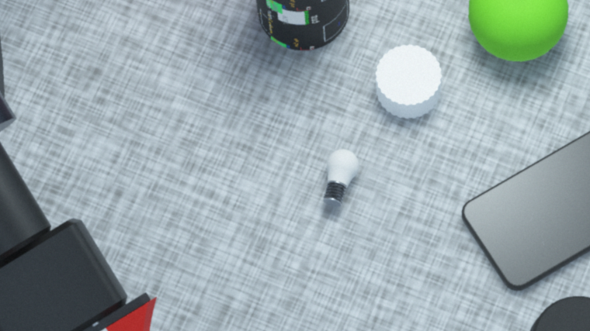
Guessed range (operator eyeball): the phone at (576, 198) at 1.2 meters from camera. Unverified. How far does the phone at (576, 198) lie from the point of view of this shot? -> 1.62 meters
